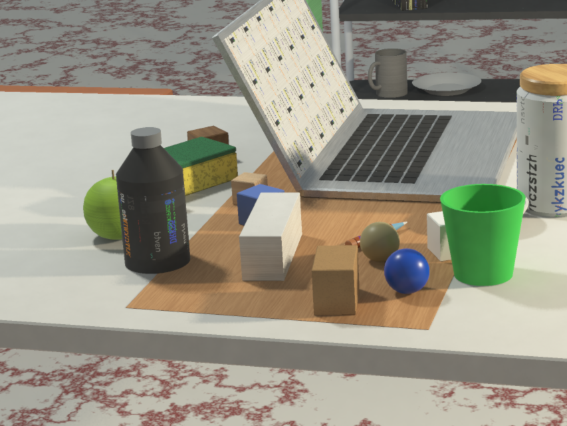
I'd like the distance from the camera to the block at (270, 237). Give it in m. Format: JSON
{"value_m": 1.39}
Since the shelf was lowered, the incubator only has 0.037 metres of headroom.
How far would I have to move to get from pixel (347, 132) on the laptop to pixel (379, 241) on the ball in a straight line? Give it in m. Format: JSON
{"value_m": 0.42}
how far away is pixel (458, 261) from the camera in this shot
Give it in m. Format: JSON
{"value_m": 1.37}
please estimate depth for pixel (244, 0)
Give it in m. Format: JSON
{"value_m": 5.83}
